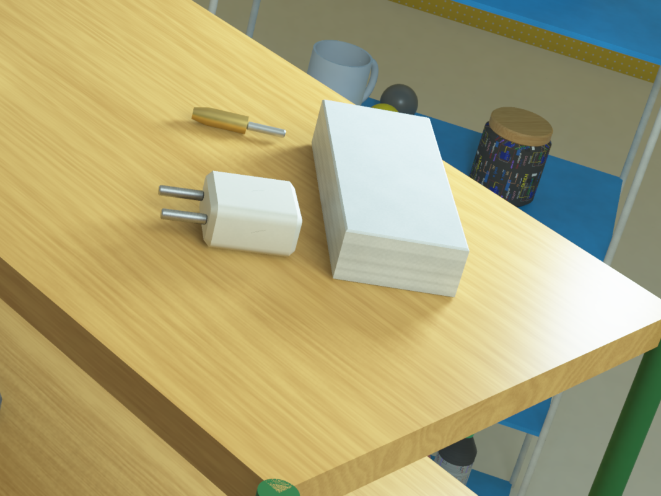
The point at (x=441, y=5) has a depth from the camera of 4.13m.
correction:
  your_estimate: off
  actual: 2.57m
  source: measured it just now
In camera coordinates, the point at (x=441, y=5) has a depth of 2.57m.
